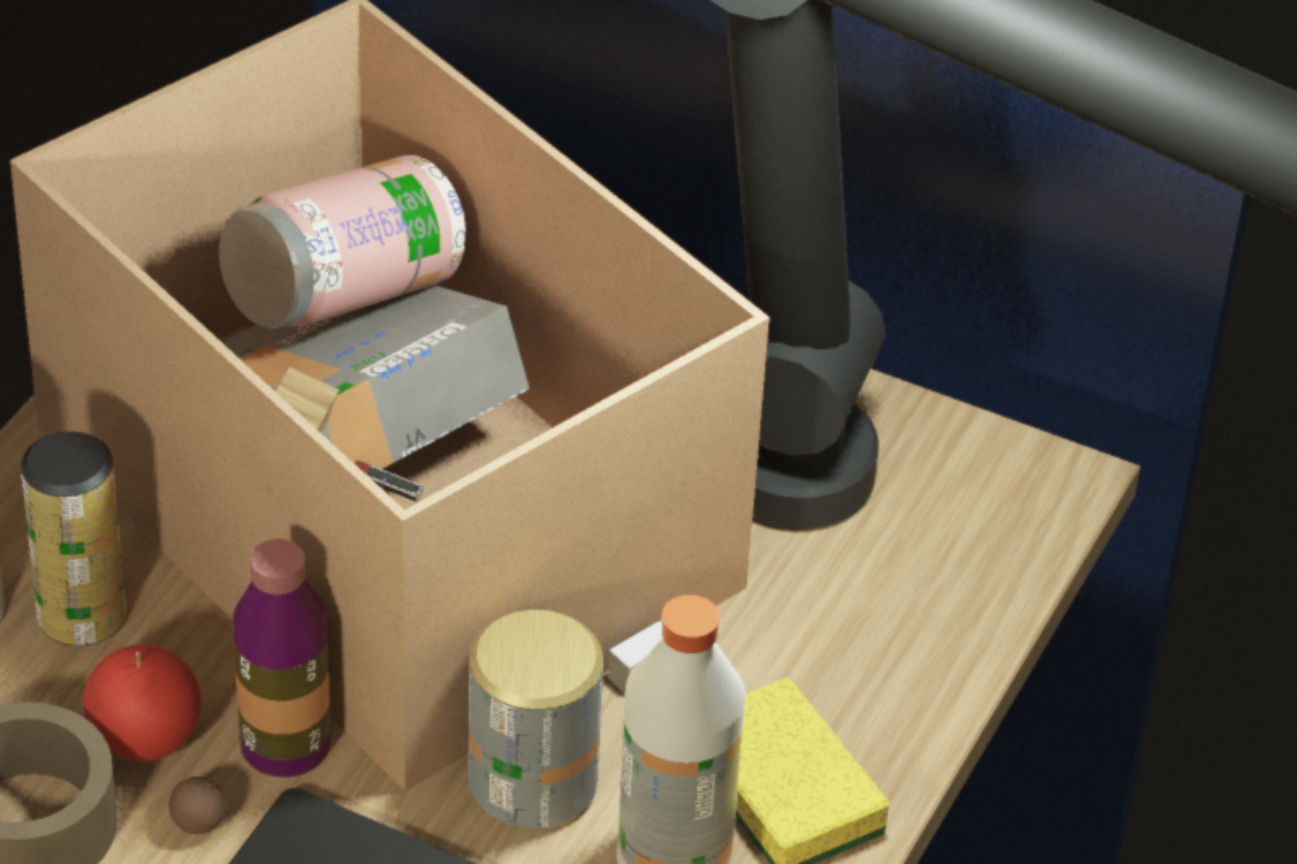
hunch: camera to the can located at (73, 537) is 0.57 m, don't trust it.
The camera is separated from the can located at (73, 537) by 2.11 m.
